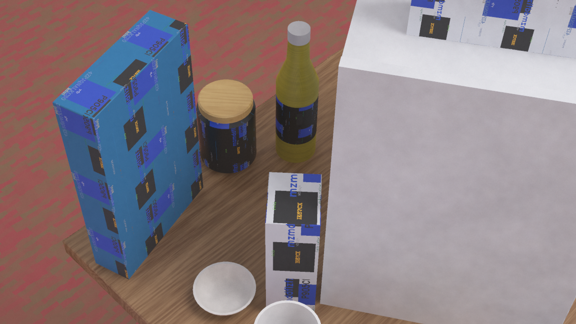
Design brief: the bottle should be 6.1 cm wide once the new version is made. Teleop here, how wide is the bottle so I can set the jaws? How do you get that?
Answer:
Depth ≈ 117.3 cm
Opposite edges: (276, 92), (318, 92)
Size in the image = 318 - 276 = 42 px
Focal length ≈ 850 px
True size = depth · size in the image / focal length = 117.3 · 42 / 850 = 5.8 cm
